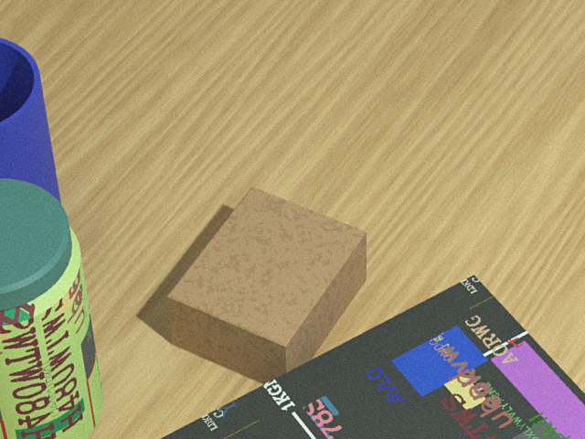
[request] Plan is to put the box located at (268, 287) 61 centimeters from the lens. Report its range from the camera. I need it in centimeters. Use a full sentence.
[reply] The box located at (268, 287) is at a depth of 96.4 centimeters.
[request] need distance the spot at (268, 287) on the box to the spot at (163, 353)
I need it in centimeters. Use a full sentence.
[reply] As the crow flies, the spot at (268, 287) on the box to the spot at (163, 353) is 6.7 centimeters.
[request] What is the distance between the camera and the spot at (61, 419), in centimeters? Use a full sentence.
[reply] In camera coordinates, the spot at (61, 419) has a depth of 92 centimeters.
